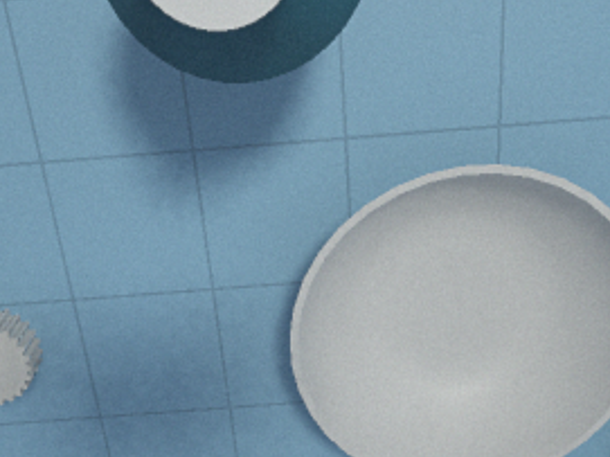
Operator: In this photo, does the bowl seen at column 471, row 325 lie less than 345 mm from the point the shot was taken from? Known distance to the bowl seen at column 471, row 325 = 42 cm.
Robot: No.
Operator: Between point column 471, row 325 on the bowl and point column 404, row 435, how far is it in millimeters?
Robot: 71 mm.
